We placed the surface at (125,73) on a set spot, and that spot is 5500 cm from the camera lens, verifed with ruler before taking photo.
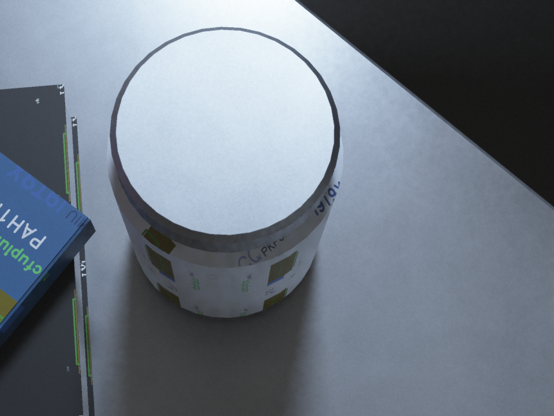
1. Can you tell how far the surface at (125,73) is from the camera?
5500 cm can't be right. It looks like about 41.5 cm.
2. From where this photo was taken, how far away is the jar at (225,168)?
roughly 29 cm
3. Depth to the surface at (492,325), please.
roughly 39.4 cm
